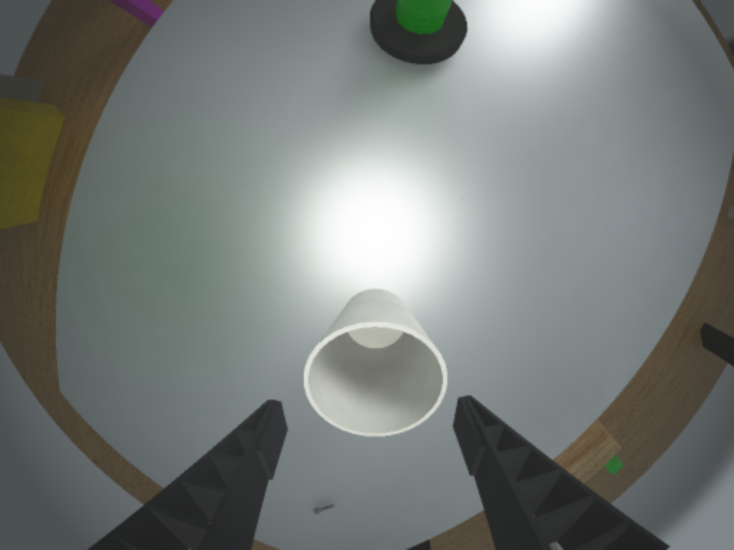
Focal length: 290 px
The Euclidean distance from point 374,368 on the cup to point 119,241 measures 334 millimeters.
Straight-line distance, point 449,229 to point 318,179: 124 millimeters.
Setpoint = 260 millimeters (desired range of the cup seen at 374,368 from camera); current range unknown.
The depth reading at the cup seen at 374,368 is 247 millimeters.
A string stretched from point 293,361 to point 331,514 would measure 330 millimeters.
